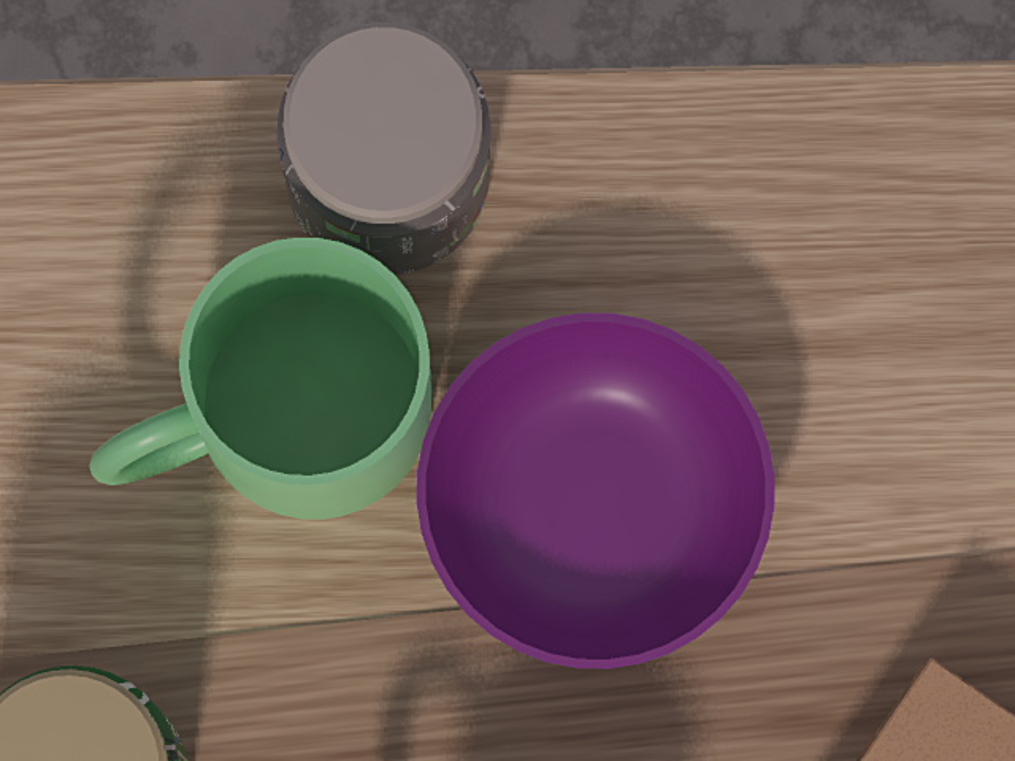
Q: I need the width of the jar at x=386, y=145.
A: 0.2 feet
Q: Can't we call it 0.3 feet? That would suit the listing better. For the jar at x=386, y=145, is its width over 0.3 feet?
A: No
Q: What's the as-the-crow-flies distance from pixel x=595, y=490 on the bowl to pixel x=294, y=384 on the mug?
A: 0.3 feet
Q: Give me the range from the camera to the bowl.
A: 5.3 feet
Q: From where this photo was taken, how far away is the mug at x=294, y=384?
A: 5.4 feet
